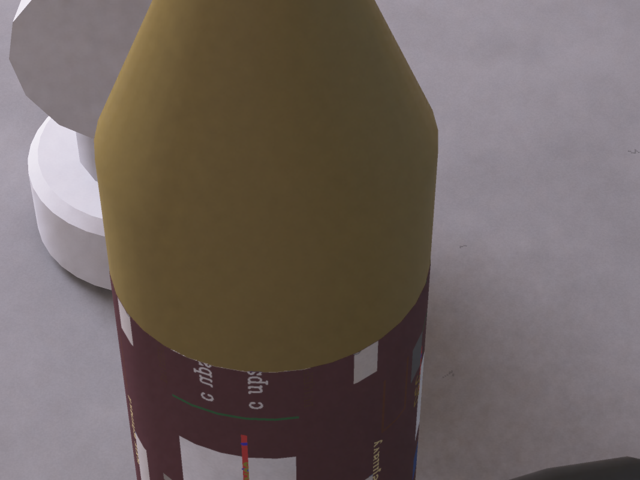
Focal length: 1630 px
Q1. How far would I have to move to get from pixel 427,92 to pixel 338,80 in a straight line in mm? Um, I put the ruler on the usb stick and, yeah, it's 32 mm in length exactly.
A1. 336

